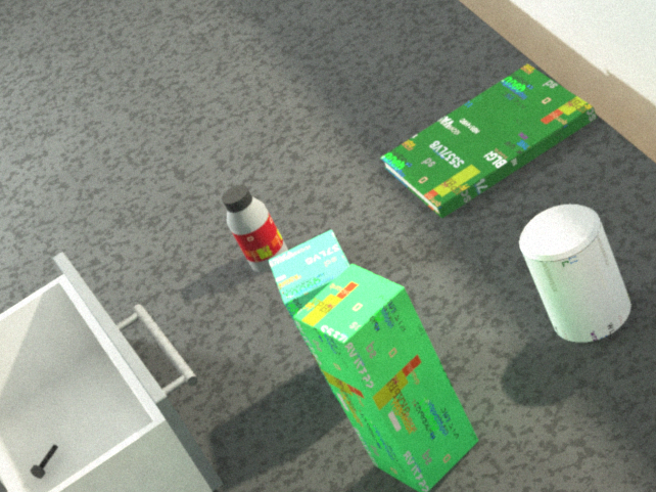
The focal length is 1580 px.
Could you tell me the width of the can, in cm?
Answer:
7 centimeters
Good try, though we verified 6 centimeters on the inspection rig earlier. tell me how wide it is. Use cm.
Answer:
6 centimeters
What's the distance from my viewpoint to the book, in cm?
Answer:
144 centimeters
